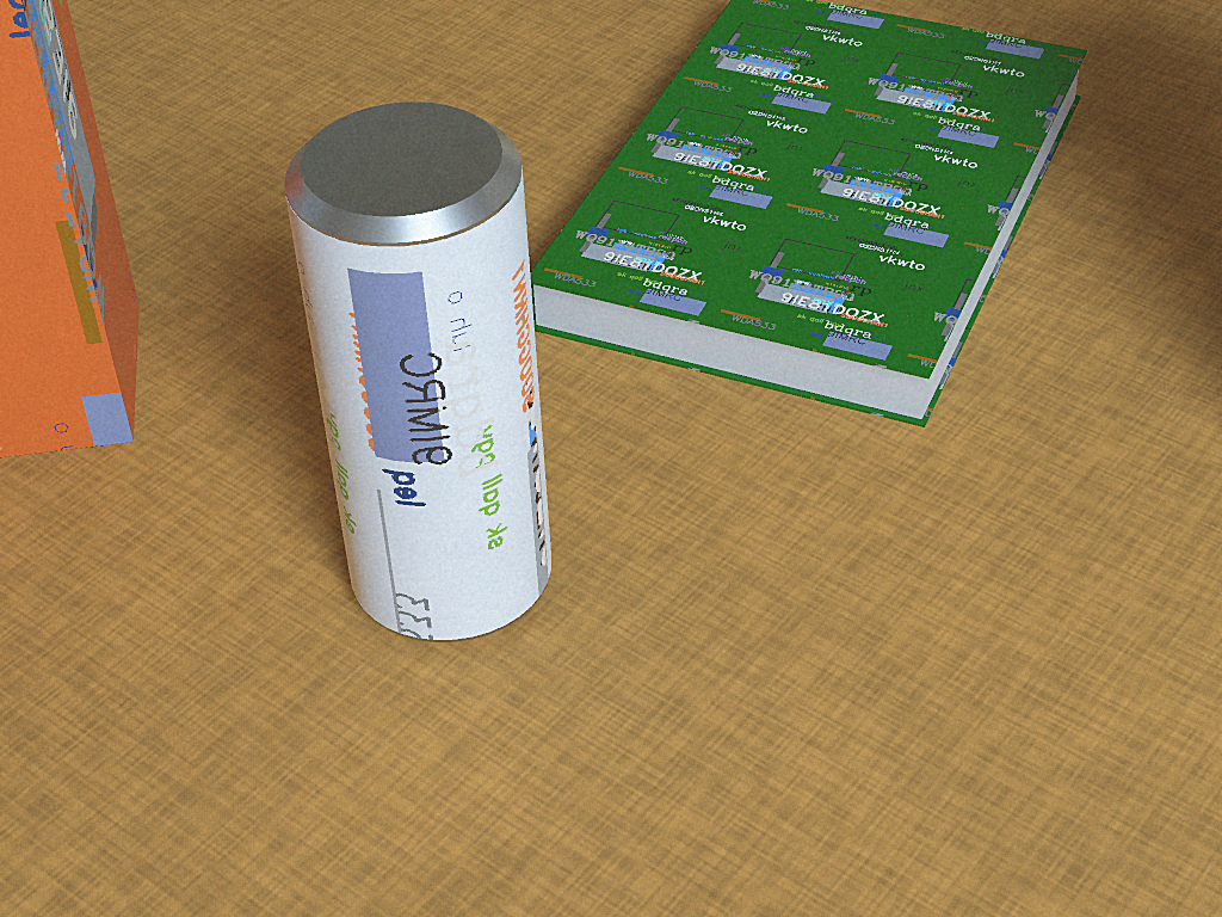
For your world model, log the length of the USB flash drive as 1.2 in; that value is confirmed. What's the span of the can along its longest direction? 5.4 in
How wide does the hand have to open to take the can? 2 in
